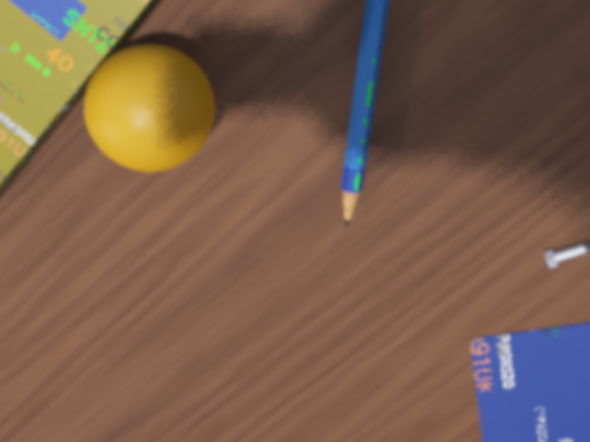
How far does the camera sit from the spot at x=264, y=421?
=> 355 mm
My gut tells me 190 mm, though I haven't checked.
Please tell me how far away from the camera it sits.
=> 355 mm
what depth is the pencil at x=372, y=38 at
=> 271 mm
